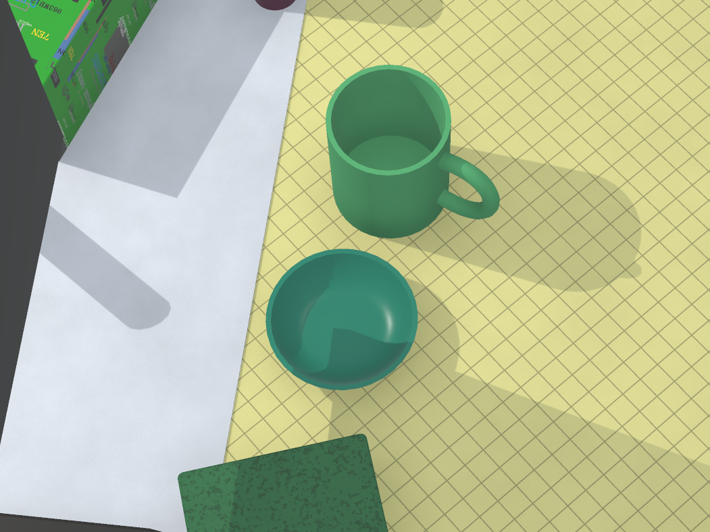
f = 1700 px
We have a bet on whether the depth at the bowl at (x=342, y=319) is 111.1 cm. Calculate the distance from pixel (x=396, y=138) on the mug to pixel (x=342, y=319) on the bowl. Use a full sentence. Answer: The Euclidean distance from pixel (x=396, y=138) on the mug to pixel (x=342, y=319) on the bowl measures 12.2 cm.
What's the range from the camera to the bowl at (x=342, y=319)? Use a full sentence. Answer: Along the camera's viewing axis, the bowl at (x=342, y=319) is 98.2 cm out.
